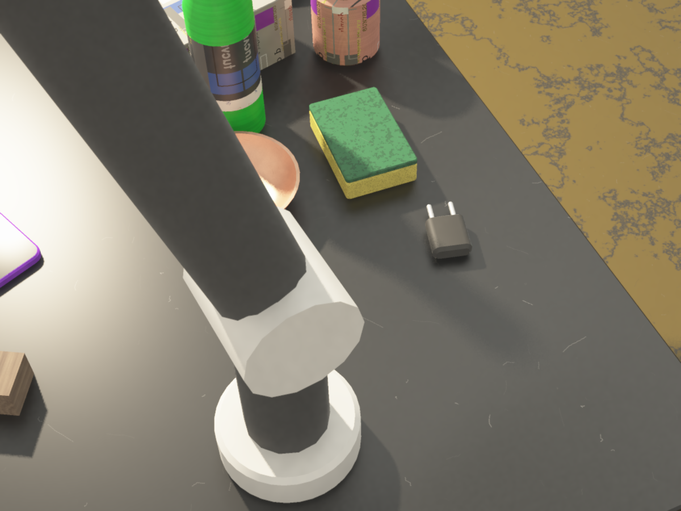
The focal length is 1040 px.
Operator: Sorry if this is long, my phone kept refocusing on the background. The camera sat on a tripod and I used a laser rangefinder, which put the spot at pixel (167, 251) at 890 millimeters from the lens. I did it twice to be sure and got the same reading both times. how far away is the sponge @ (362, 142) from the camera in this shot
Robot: About 927 millimeters.
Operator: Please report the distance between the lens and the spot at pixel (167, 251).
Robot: 890 millimeters.
